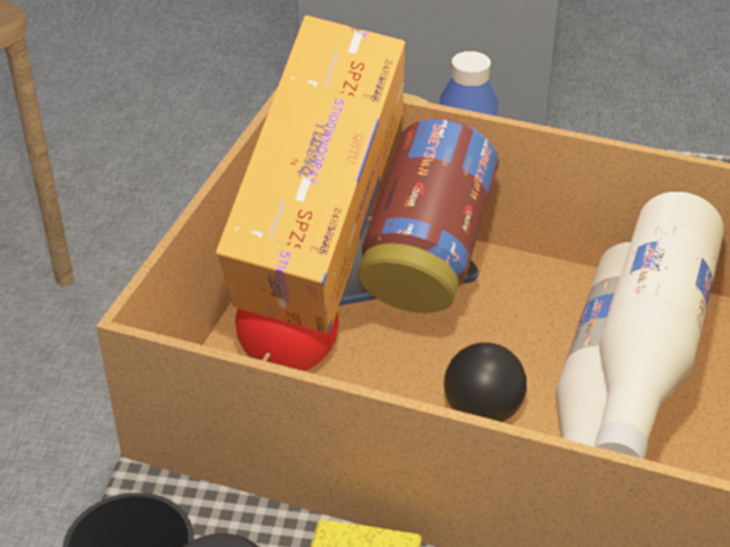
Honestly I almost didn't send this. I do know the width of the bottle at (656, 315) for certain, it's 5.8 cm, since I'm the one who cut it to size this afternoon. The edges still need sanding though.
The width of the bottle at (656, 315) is 5.8 cm.
